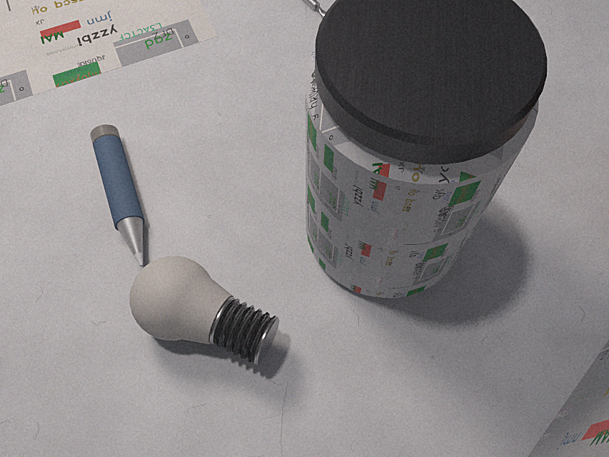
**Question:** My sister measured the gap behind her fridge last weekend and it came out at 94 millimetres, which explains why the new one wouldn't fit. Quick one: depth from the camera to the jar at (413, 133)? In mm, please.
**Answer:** The depth at the jar at (413, 133) is 183 millimetres.

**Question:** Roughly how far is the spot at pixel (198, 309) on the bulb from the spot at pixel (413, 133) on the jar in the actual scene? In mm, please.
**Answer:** As the crow flies, the spot at pixel (198, 309) on the bulb to the spot at pixel (413, 133) on the jar is 140 millimetres.

